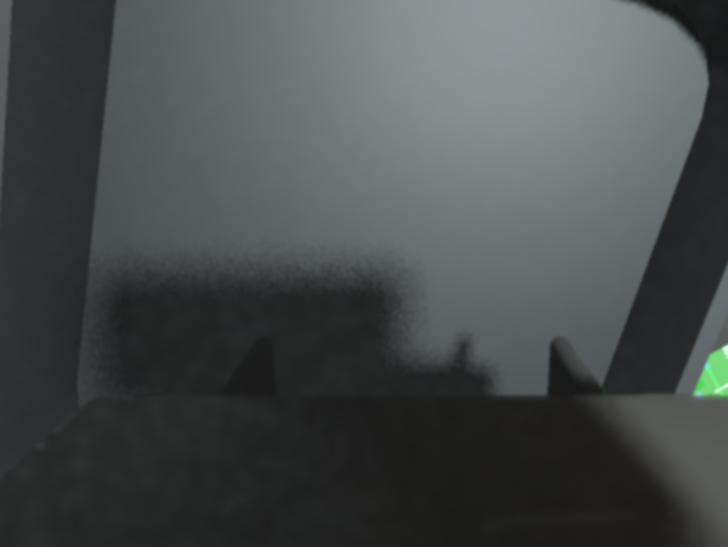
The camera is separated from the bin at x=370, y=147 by 29.4 cm.
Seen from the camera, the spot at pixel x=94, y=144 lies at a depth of 30.1 cm.
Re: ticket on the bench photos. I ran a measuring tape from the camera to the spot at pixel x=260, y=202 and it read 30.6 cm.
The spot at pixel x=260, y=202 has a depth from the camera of 30.6 cm.
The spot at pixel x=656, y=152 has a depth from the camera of 28 cm.
